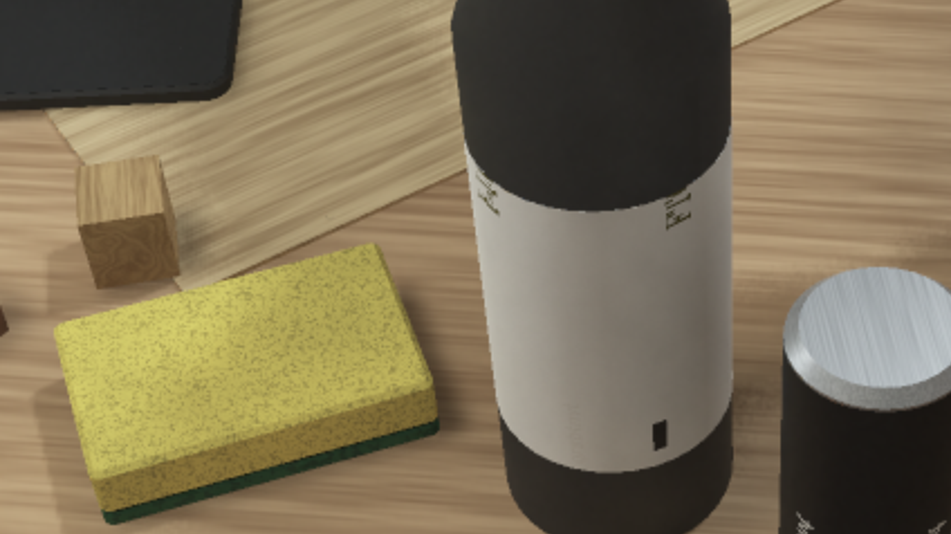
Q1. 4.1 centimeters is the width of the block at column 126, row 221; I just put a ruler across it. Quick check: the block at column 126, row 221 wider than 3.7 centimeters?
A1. yes

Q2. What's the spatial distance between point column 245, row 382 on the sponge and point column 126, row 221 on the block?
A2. It comes to 11.2 centimeters.

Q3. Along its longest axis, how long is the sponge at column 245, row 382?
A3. It's 14.4 centimeters long.

